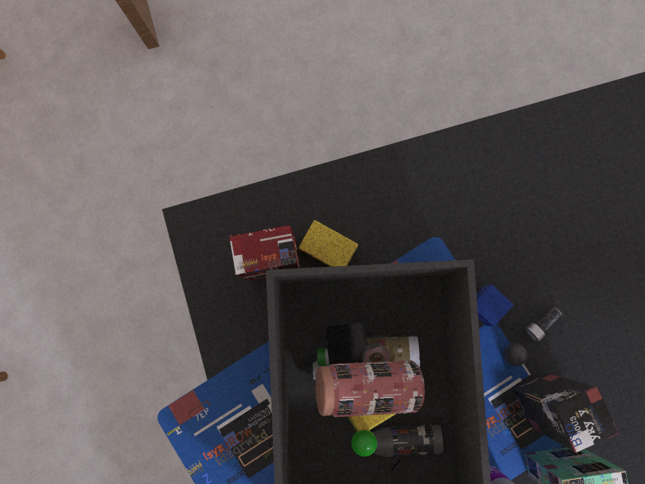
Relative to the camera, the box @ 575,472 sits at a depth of 38 in.
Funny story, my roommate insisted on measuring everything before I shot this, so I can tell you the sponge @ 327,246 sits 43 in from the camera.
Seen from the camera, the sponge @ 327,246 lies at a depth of 43 in.
